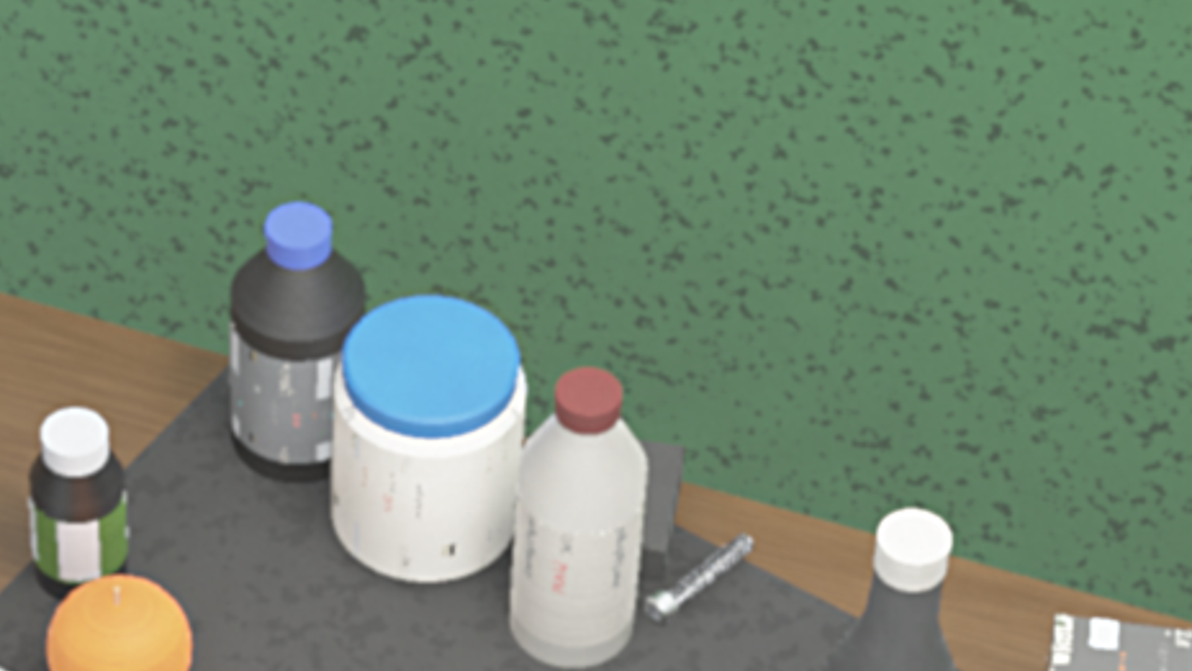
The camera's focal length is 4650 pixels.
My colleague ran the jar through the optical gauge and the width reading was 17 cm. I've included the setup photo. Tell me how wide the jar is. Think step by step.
Actual span = 17.0 cm (given)
So the width is 17.0 cm.
